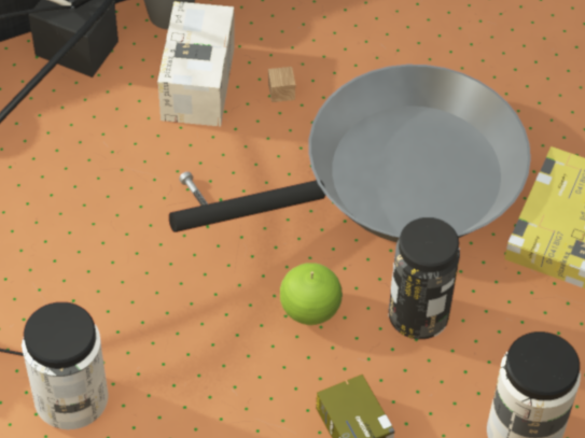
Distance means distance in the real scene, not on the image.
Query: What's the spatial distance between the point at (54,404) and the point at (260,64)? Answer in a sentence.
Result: The segment joining the point at (54,404) and the point at (260,64) has a length of 0.52 m.
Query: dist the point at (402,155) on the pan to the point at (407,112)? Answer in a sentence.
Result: The distance from the point at (402,155) on the pan to the point at (407,112) is 0.06 m.
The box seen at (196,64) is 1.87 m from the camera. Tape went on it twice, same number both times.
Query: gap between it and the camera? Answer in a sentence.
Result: Seen from the camera, the box seen at (196,64) lies at a depth of 1.87 m.
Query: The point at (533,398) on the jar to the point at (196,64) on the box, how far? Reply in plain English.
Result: Straight-line distance, the point at (533,398) on the jar to the point at (196,64) on the box: 0.56 m.
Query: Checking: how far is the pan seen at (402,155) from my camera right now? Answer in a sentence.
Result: The distance from the camera to the pan seen at (402,155) is 1.88 m.
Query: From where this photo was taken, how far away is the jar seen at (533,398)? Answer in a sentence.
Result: The camera sees the jar seen at (533,398) at a depth of 1.56 m.
